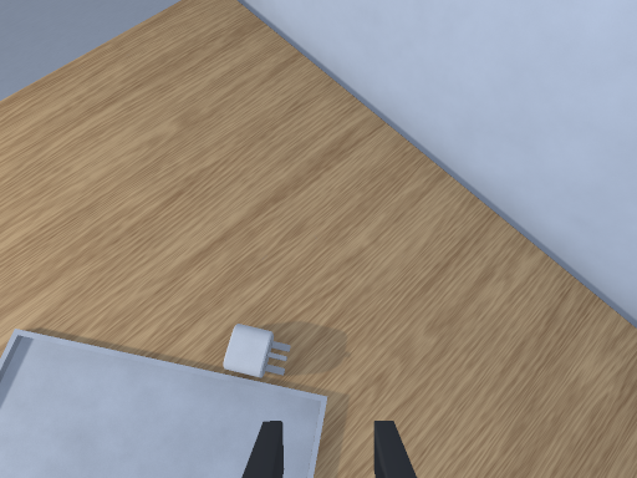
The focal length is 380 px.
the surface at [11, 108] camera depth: 18.3 in
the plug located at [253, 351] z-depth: 13.4 in
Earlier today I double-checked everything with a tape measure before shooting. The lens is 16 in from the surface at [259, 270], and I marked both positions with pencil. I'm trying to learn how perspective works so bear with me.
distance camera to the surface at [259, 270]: 16 in
